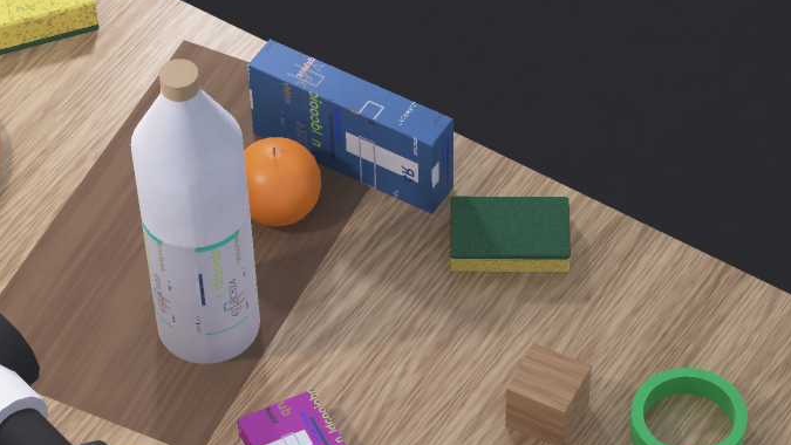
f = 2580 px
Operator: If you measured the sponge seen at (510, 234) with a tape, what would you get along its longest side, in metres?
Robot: ~0.1 m
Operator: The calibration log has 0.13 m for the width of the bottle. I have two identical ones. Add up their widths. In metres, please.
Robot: 0.26 m
